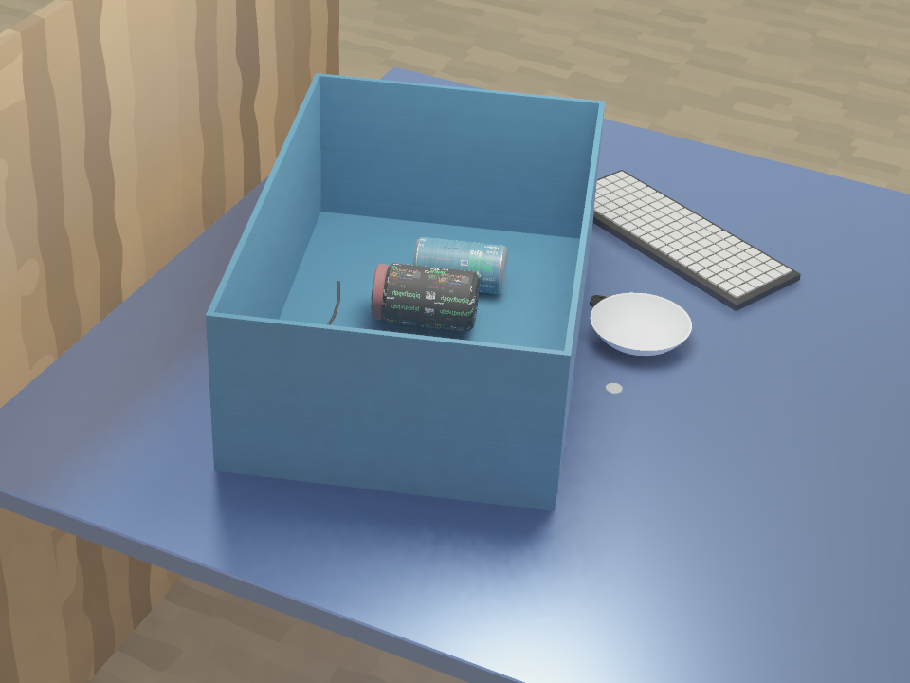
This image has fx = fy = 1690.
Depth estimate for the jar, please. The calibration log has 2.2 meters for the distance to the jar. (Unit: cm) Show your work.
Depth = 220.0 cm, as given
No estimate is needed, so the answer is 220.0 cm.
